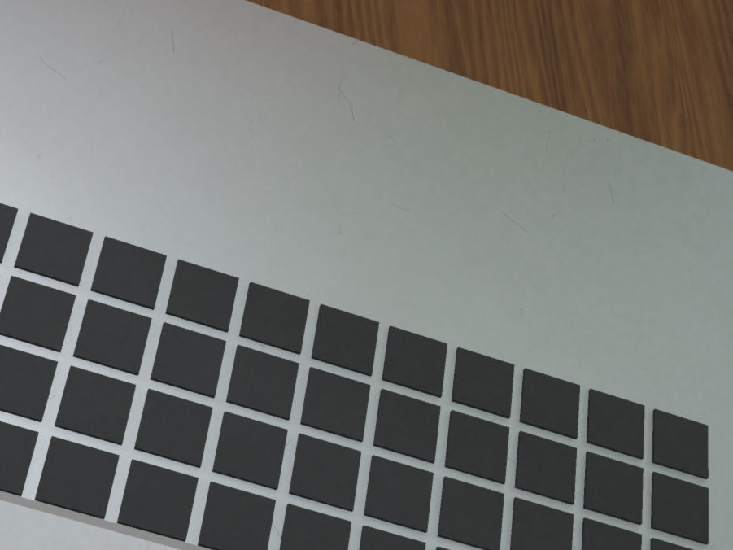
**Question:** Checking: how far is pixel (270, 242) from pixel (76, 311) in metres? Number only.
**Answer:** 0.057

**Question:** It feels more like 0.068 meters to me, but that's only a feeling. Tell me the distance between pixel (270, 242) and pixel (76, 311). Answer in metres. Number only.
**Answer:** 0.057

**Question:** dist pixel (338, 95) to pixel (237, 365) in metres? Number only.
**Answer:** 0.096

